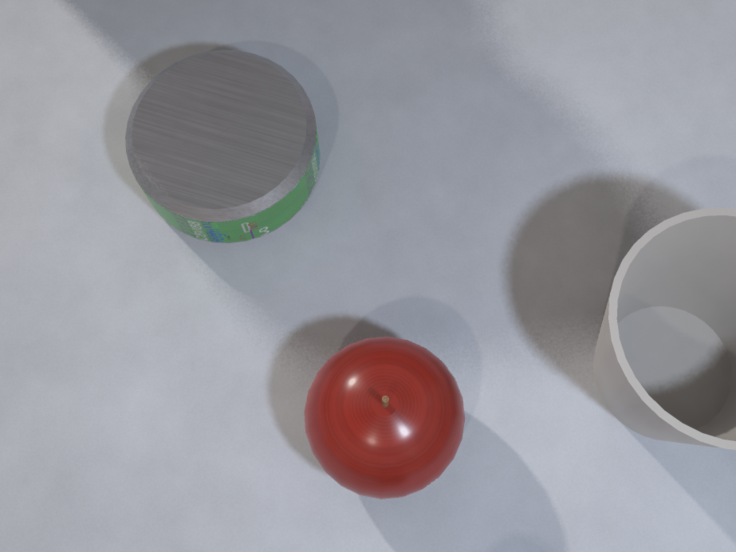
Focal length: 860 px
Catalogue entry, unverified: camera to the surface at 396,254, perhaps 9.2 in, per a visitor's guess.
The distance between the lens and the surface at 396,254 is 15.6 in.
